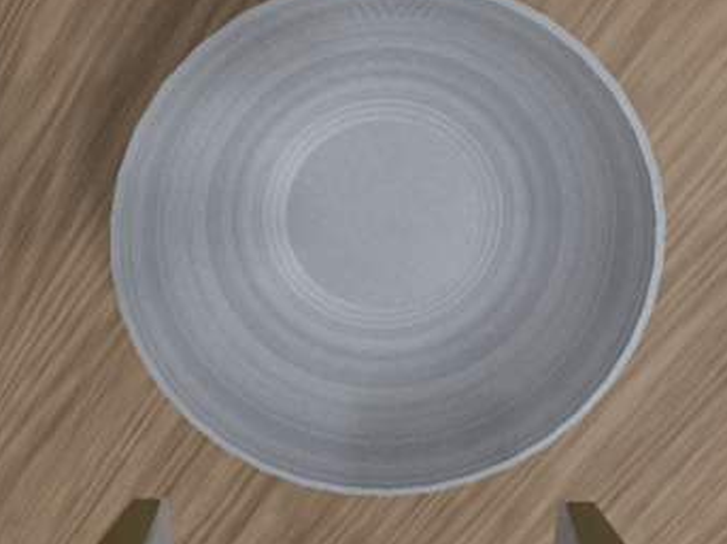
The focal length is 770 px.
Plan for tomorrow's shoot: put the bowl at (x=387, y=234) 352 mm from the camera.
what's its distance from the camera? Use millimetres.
310 mm

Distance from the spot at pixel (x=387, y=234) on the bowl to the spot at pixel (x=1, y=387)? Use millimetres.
180 mm

